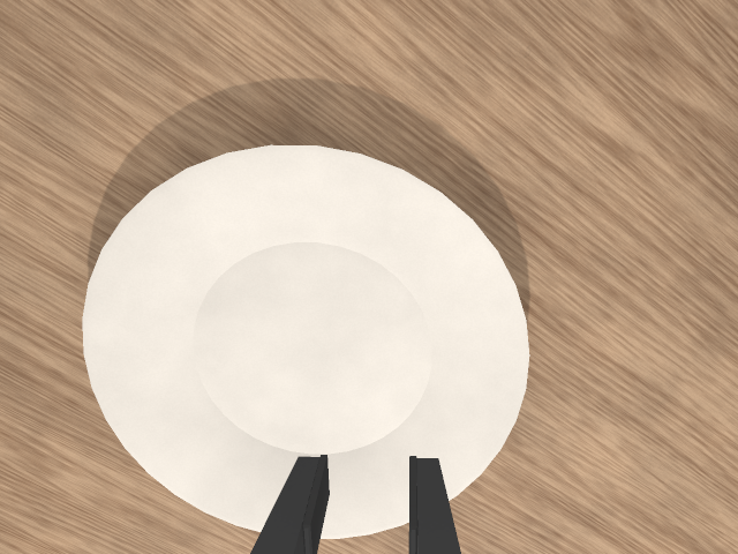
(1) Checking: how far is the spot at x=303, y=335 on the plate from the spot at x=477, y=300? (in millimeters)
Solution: 85mm
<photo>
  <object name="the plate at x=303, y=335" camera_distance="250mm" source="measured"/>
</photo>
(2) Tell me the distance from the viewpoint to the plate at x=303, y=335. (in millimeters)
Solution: 250mm
